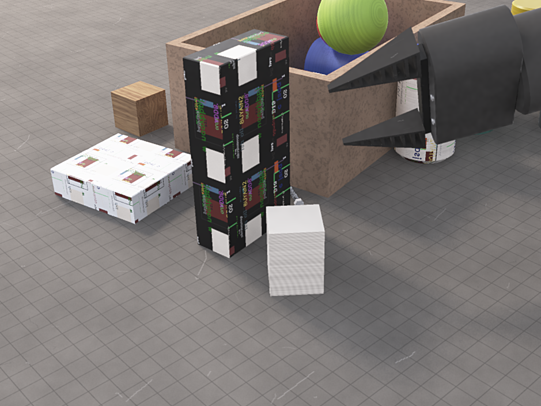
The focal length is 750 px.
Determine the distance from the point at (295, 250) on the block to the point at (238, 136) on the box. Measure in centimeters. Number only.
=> 10.3
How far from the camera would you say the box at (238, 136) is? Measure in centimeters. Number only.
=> 60.5
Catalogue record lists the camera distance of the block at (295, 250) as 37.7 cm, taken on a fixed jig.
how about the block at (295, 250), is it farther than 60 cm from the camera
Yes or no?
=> no
